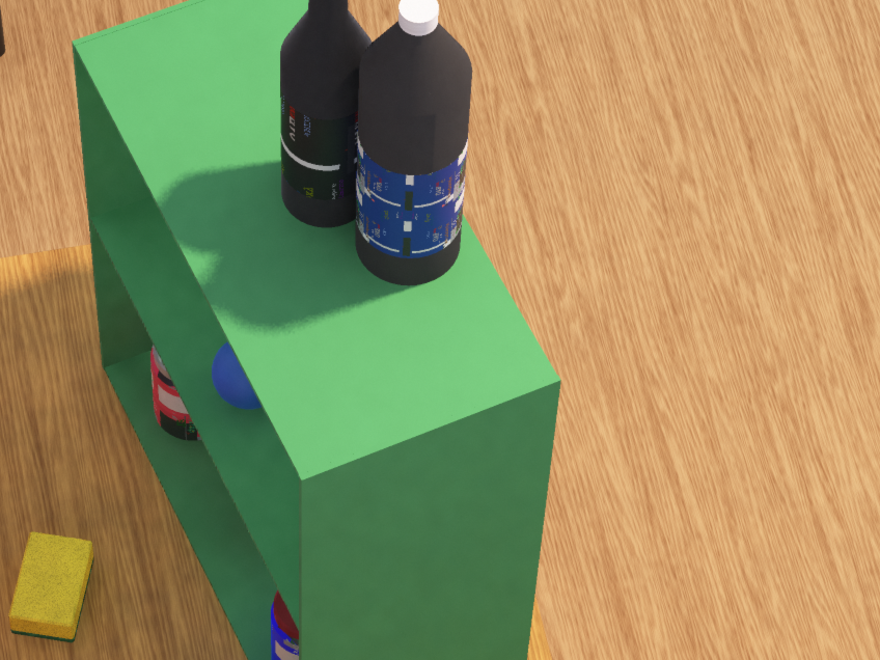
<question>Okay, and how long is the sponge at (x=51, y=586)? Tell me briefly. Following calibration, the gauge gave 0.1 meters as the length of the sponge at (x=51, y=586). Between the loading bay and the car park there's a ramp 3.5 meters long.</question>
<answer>It's 0.1 meters long.</answer>
